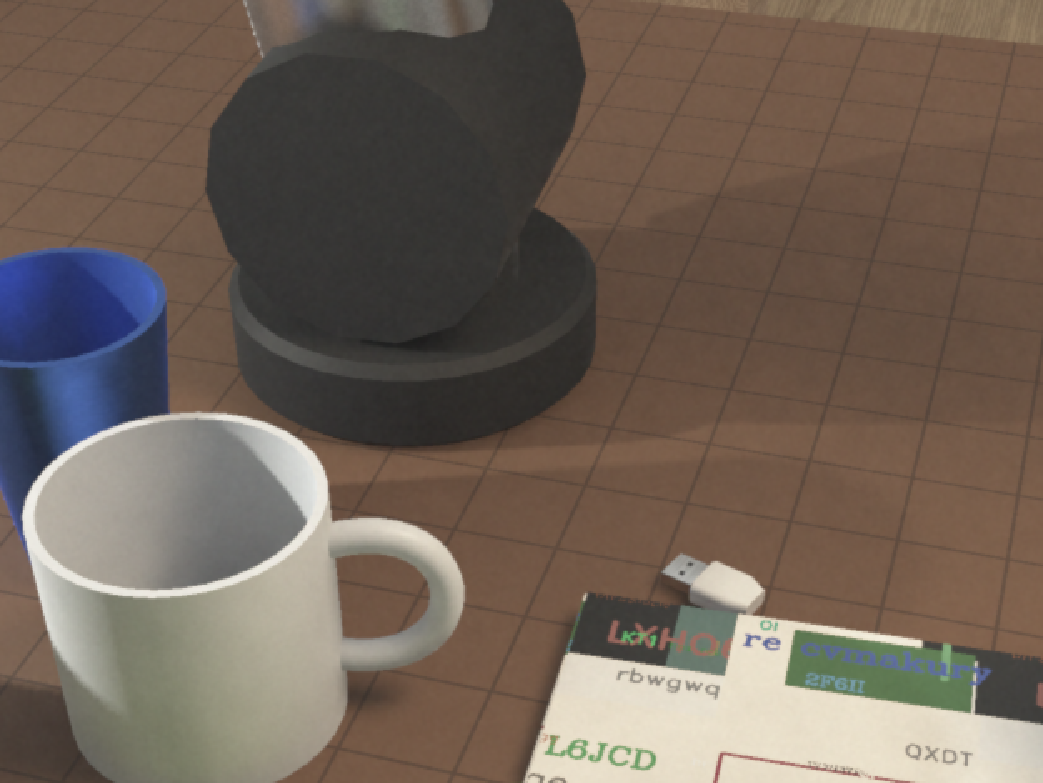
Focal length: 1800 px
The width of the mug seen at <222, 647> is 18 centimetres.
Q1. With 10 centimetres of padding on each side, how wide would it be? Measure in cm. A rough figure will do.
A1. 38 centimetres

